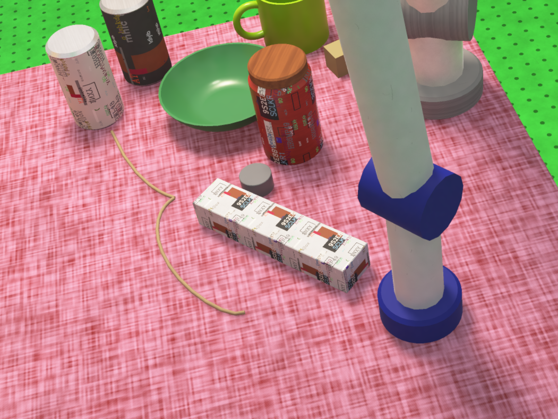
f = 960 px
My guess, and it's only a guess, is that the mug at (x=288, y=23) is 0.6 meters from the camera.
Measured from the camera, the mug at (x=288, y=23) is 1.245 meters away.
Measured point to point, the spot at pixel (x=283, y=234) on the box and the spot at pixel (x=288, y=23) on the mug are 0.355 meters apart.
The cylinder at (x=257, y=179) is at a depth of 1.098 meters.
